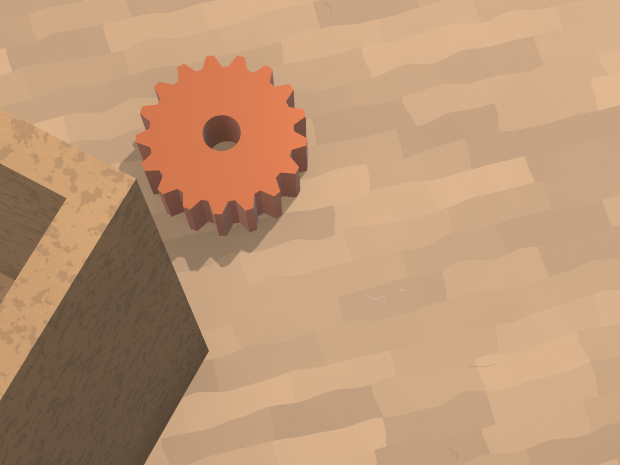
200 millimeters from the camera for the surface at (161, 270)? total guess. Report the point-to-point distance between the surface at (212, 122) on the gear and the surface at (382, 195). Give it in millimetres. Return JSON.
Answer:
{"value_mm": 64}
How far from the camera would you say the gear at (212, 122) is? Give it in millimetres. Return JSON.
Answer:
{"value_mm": 422}
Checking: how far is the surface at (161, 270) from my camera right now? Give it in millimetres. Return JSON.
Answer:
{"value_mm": 312}
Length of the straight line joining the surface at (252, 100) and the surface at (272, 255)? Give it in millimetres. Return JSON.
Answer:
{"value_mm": 53}
